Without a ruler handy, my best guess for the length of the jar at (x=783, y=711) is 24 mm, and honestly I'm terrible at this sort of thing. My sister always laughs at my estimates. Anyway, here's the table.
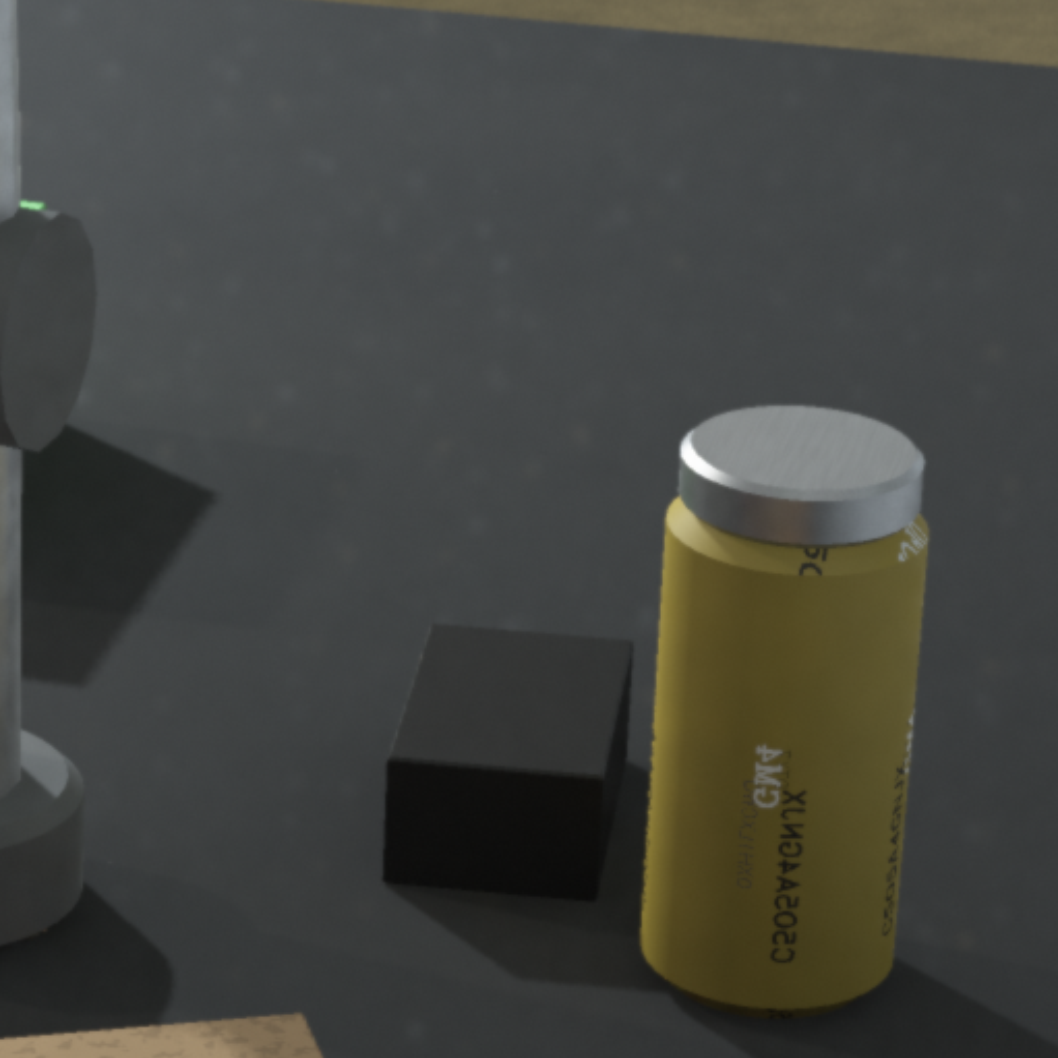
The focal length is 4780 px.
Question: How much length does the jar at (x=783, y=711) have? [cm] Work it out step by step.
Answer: Depth: about 116.6 cm
Edges: (756, 1015), (807, 406)
Size in the image = sqrt((807 - 756)^2 + (1015 - 406)^2) = 611 px
True size = depth * size in the image / focal length = 116.6 * 611 / 4780 = 14.9 cm
